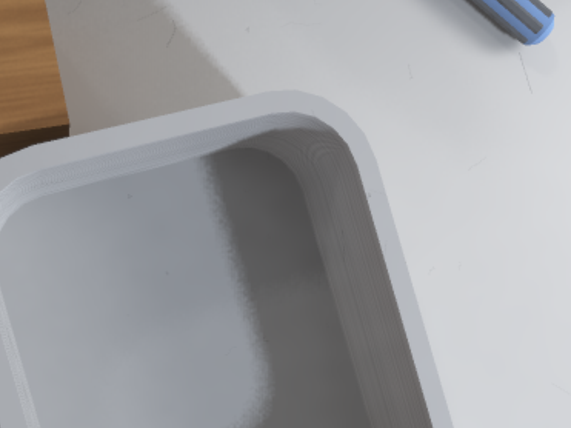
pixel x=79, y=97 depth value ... 25.7 cm.
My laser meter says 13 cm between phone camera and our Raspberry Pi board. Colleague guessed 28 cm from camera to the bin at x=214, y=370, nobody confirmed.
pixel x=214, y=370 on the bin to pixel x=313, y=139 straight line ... 8.8 cm.
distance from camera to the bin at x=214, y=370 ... 25.7 cm.
